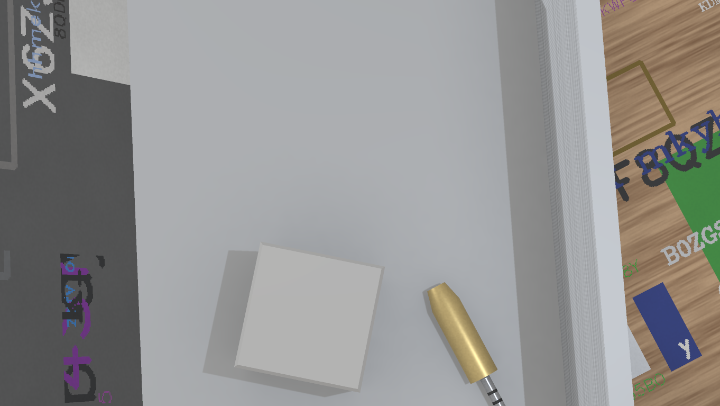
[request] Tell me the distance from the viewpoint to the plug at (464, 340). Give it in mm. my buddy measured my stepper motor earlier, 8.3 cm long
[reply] 426
